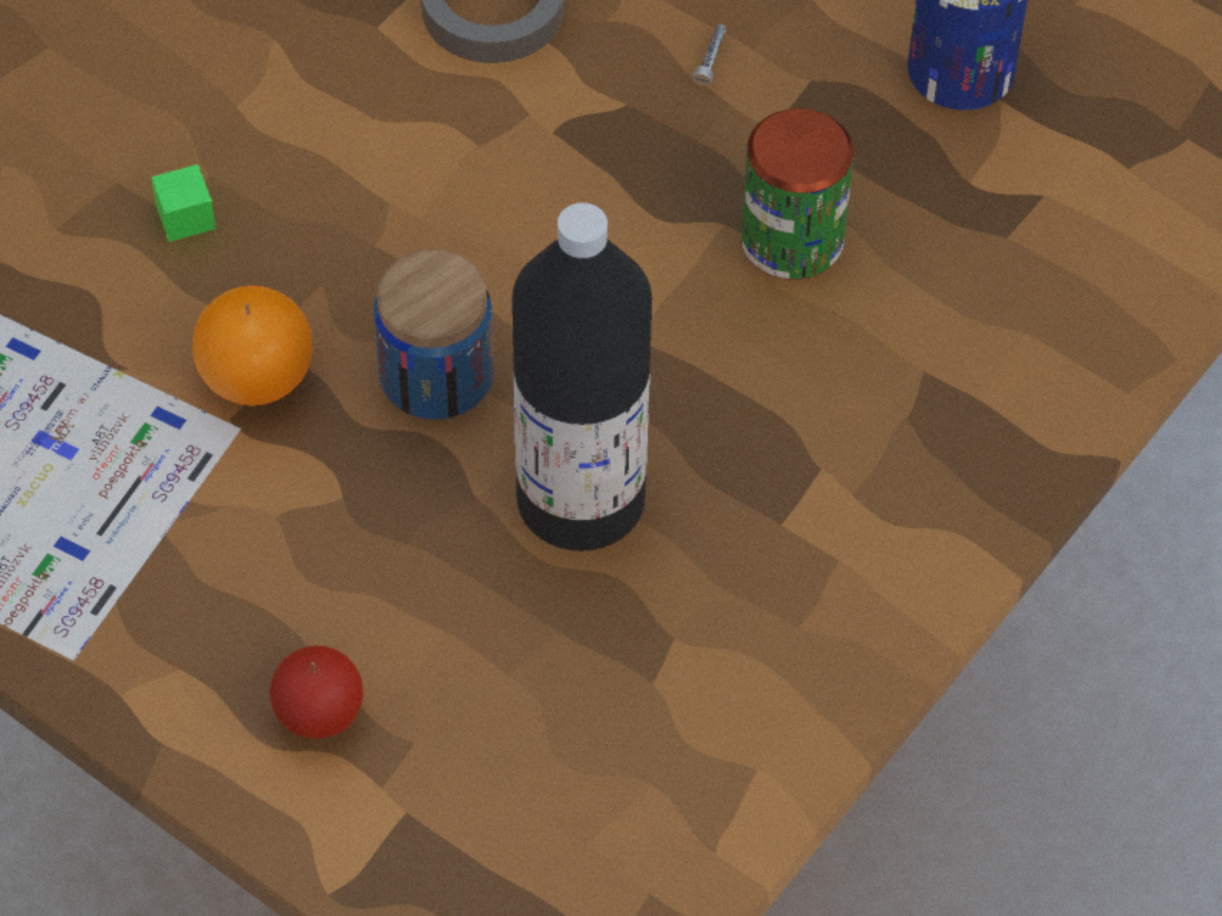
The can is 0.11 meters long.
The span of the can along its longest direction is 0.11 meters.
